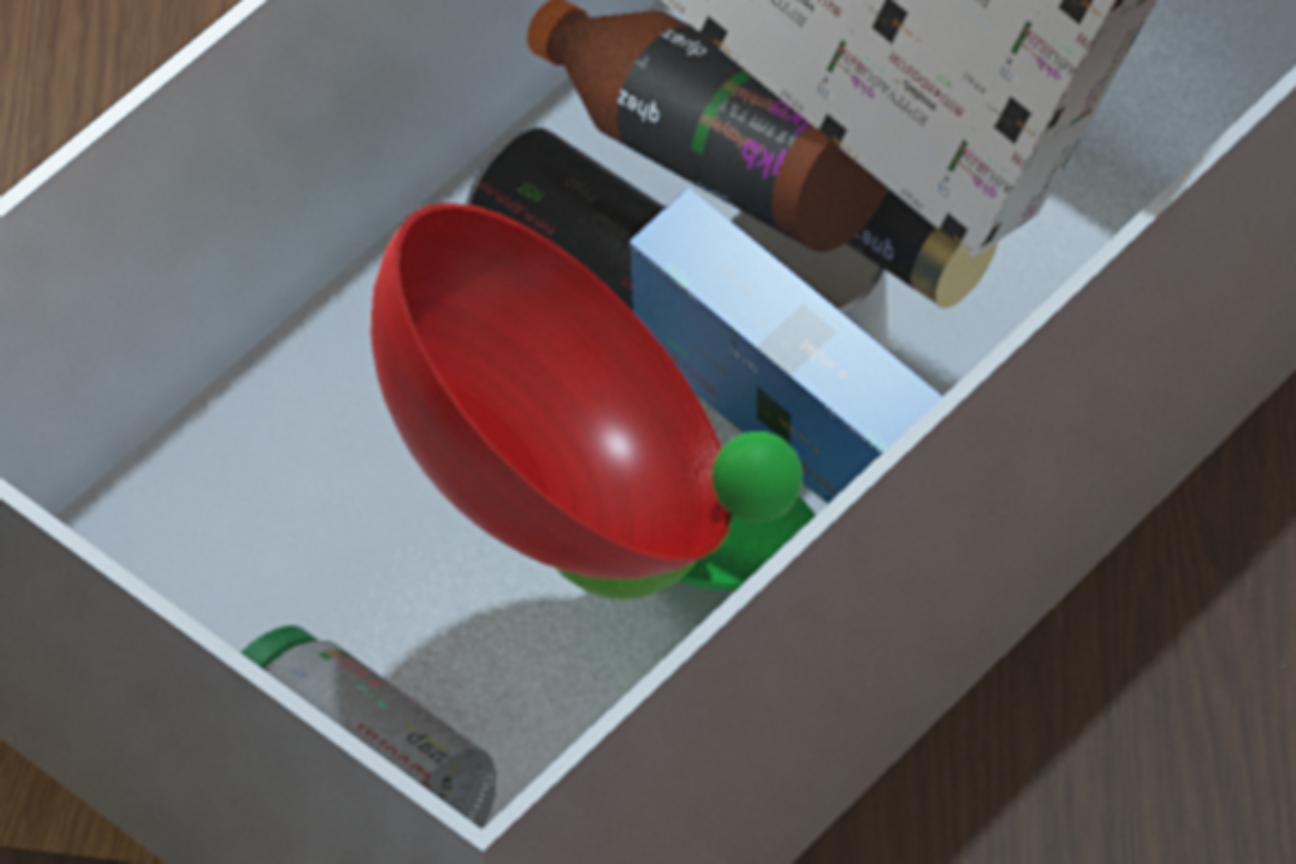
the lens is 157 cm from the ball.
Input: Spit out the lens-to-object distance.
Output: 157 cm
